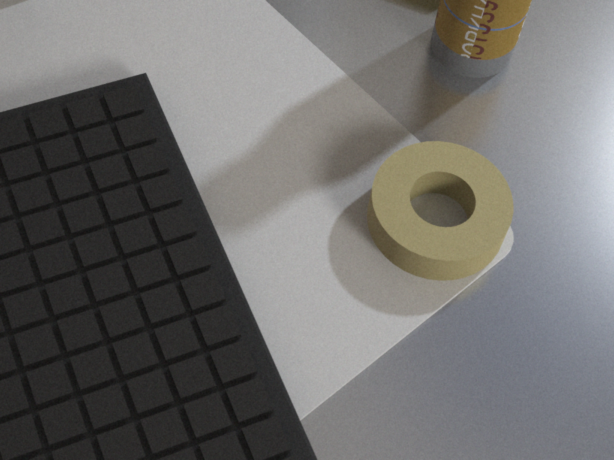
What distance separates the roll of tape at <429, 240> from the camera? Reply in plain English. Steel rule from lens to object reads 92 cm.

Measured from the camera, the roll of tape at <429, 240> is 92 cm away.

